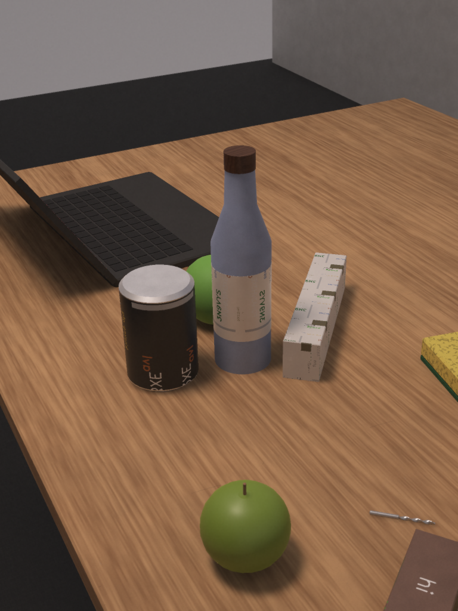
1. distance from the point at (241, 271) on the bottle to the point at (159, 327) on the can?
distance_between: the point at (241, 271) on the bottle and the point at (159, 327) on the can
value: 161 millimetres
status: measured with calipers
161 millimetres
